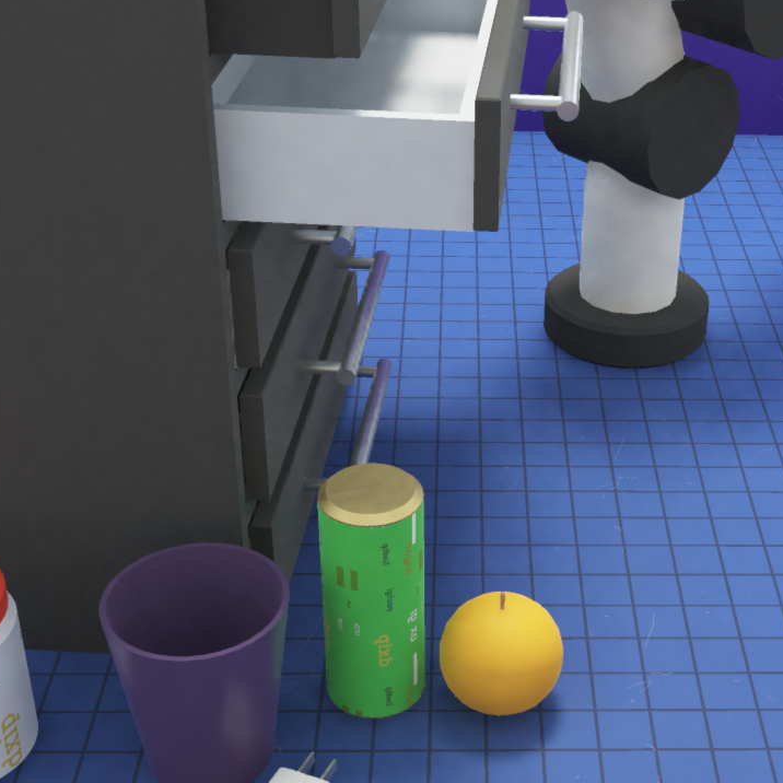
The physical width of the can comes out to 0.051 meters.
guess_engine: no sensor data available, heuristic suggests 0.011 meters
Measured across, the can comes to 0.051 meters.
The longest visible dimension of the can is 0.138 meters.
